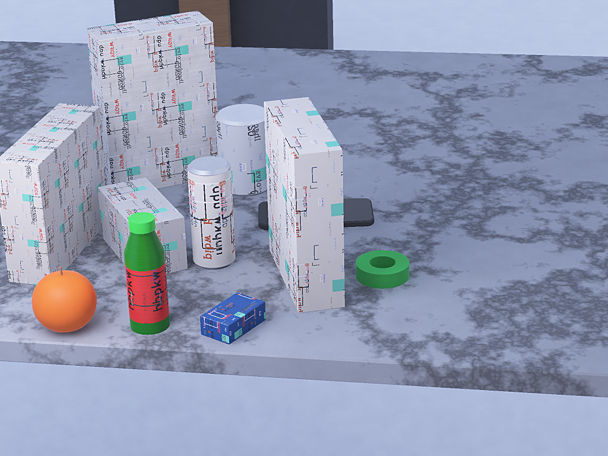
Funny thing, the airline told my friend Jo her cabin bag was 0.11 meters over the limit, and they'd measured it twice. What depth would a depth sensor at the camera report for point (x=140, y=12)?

4.66 meters

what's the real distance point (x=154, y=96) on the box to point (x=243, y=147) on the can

0.14 meters

